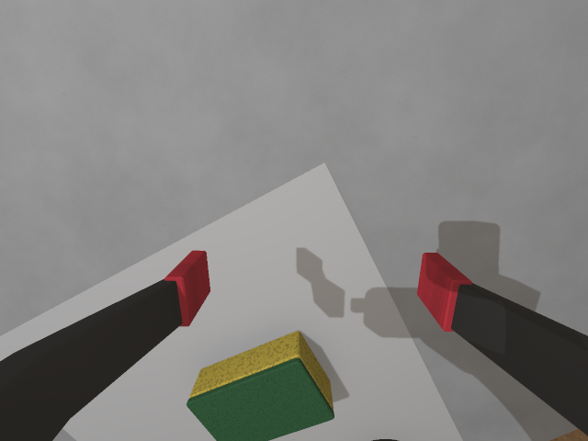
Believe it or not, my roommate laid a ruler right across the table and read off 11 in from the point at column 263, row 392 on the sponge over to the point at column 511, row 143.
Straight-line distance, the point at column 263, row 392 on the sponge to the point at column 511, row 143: 11 in.
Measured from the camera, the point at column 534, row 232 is 8.7 in away.
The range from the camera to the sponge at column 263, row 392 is 9.2 in.
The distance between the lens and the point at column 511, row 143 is 7.9 in.
